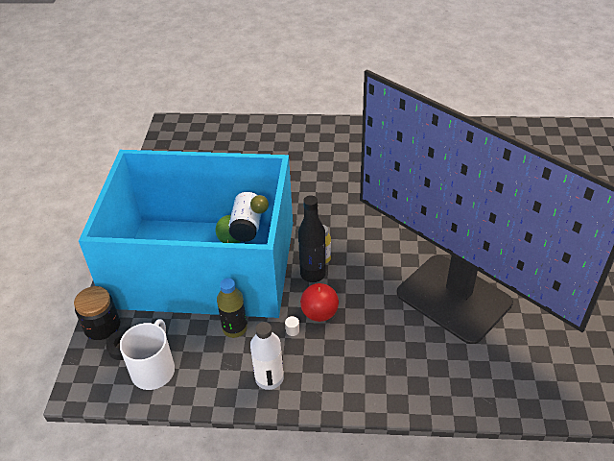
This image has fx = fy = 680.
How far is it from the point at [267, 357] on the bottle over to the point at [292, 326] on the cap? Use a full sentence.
A straight line from the point at [267, 357] on the bottle to the point at [292, 326] on the cap would be 164 mm long.
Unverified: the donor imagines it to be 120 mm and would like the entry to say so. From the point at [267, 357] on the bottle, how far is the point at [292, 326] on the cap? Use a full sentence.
The vector from the point at [267, 357] on the bottle to the point at [292, 326] on the cap has a length of 164 mm.
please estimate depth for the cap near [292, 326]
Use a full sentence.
The cap near [292, 326] sits 1460 mm from the camera.
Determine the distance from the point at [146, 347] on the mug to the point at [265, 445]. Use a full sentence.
The 3D distance between the point at [146, 347] on the mug and the point at [265, 445] comes to 718 mm.
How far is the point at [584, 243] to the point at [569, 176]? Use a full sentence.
From the point at [584, 243] to the point at [569, 176] it is 133 mm.
